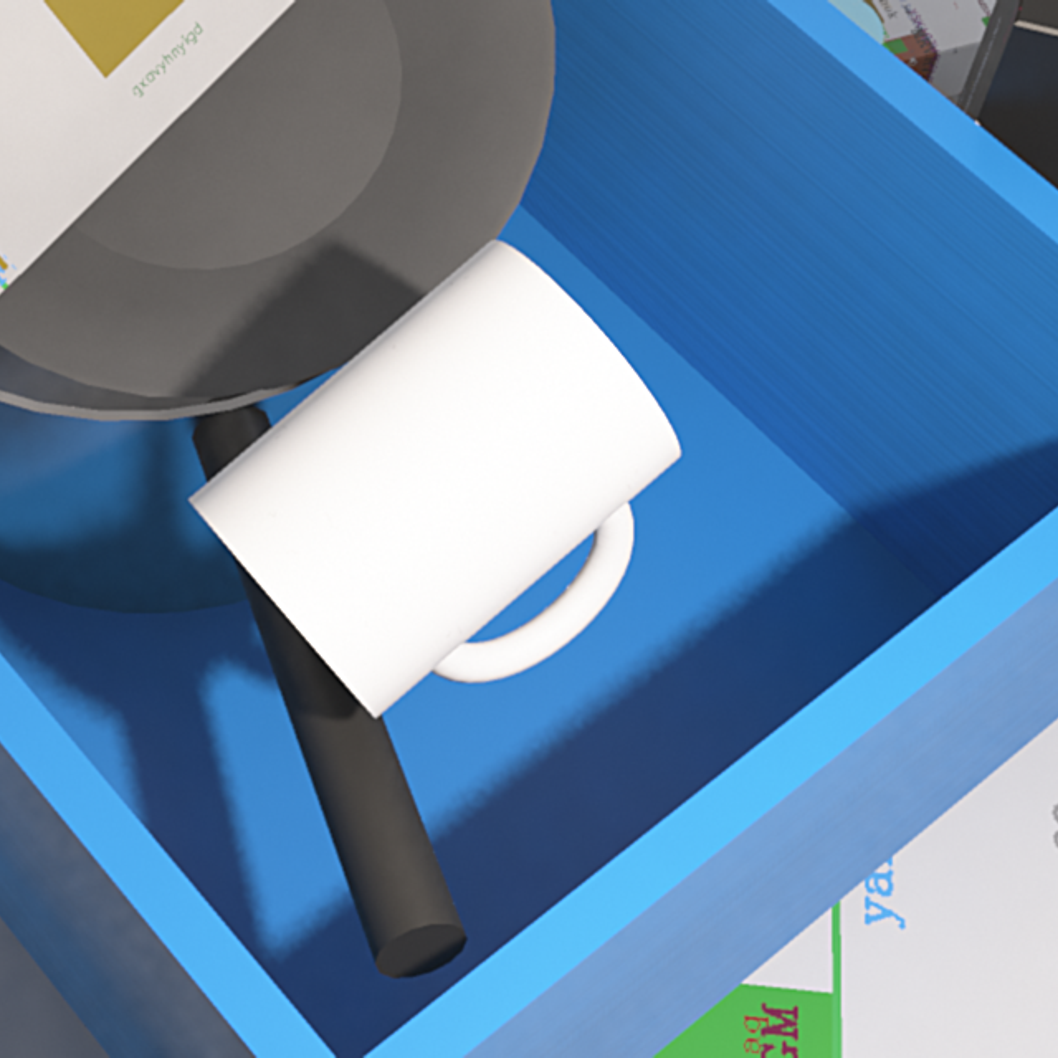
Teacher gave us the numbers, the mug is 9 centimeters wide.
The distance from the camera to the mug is 51 centimeters.
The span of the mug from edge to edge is 9 centimeters.
